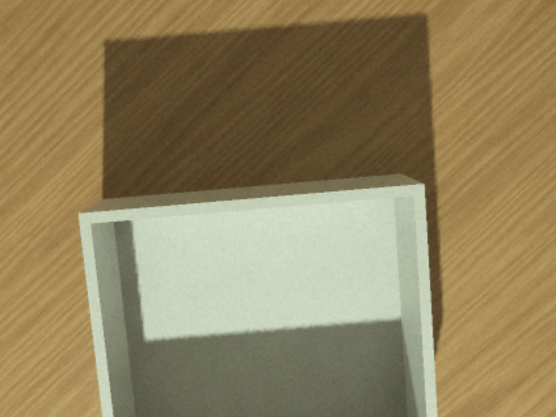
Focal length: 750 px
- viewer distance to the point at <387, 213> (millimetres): 436
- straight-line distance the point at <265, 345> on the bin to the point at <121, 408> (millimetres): 90
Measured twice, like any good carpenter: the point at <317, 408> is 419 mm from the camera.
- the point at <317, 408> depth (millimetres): 419
